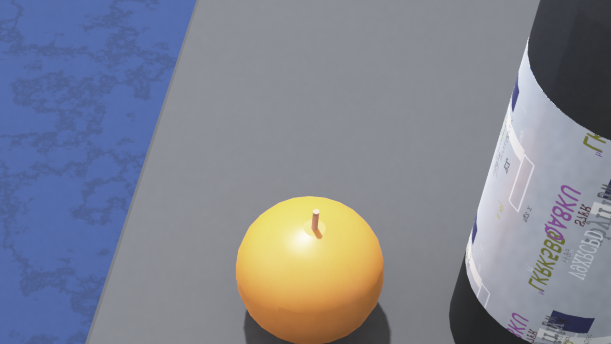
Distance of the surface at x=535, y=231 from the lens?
33.4 cm
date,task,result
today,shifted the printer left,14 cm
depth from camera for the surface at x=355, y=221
39.2 cm
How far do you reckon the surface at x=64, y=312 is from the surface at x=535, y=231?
88.8 cm
